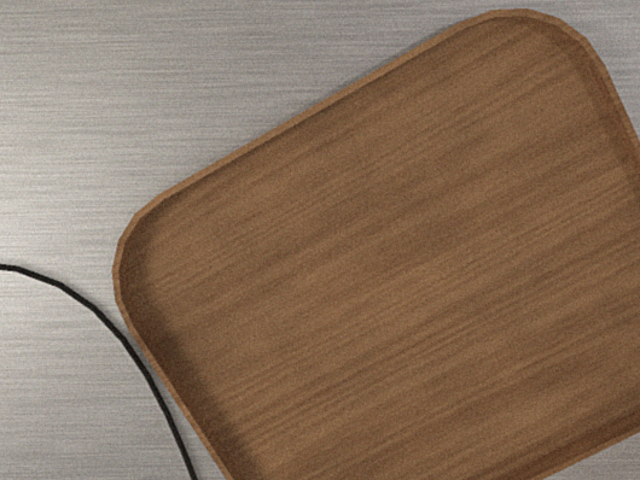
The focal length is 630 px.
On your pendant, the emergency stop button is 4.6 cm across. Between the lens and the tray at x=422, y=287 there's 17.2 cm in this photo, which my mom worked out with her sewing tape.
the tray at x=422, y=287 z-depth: 17.2 cm.
